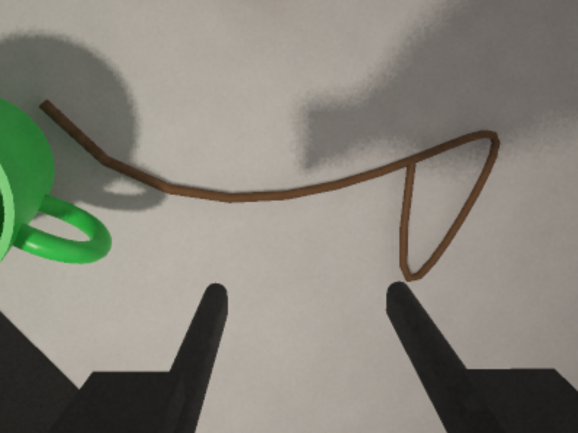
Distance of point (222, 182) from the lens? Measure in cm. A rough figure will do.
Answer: 28 cm.
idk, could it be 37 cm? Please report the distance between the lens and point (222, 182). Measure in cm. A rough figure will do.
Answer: 28 cm.
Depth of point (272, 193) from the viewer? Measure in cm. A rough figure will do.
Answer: 29 cm.
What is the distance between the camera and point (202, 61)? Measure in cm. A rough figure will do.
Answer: 26 cm.
